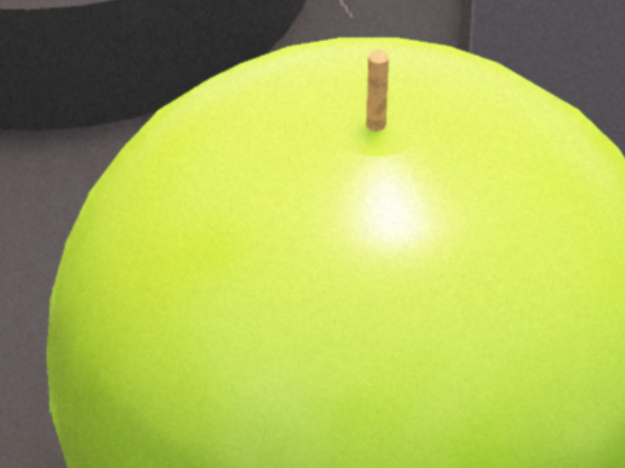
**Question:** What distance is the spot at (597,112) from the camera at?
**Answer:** 44.6 centimetres

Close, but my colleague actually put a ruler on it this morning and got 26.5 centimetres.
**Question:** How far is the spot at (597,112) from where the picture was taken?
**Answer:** 26.5 centimetres

